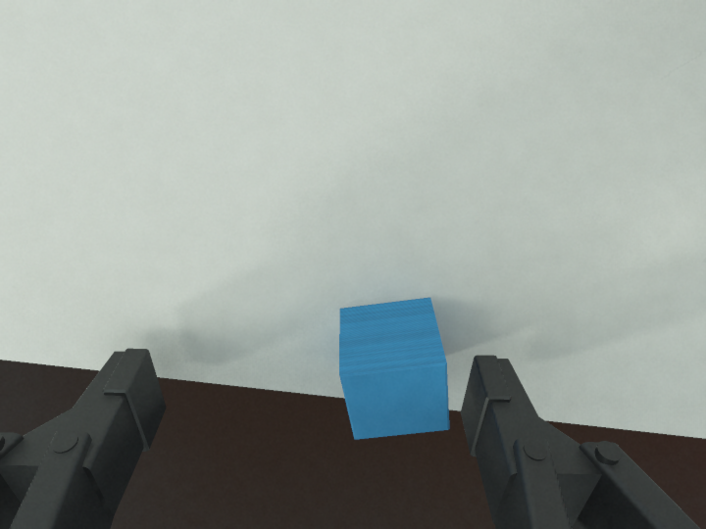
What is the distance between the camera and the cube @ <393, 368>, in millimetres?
102 mm
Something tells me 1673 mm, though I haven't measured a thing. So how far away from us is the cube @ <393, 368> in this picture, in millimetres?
102 mm
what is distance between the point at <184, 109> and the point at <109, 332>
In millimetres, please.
68 mm
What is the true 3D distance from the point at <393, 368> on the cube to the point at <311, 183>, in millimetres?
44 mm
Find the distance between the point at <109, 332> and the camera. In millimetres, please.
126 mm
